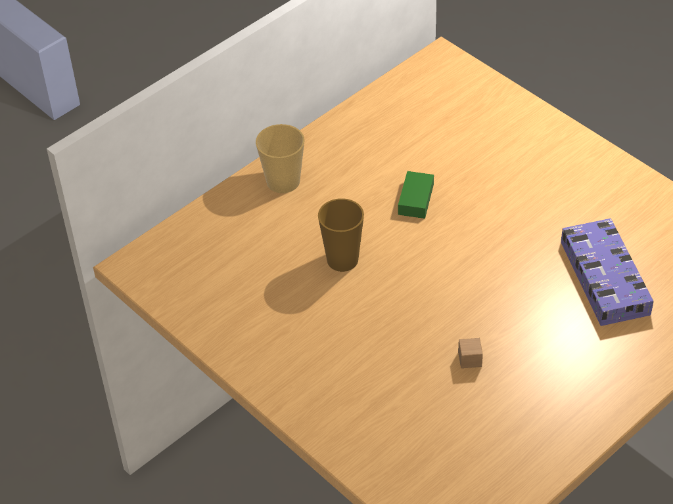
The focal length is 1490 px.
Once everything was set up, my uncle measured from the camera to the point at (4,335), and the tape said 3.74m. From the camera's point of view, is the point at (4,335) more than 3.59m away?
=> Yep
